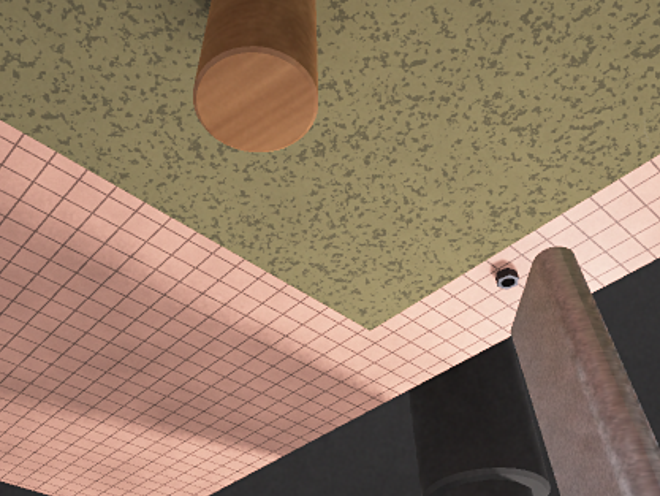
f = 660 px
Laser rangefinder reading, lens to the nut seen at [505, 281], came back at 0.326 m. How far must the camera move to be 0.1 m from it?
0.226 m
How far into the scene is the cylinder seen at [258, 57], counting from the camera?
0.17 m
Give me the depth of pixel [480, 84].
0.245 m
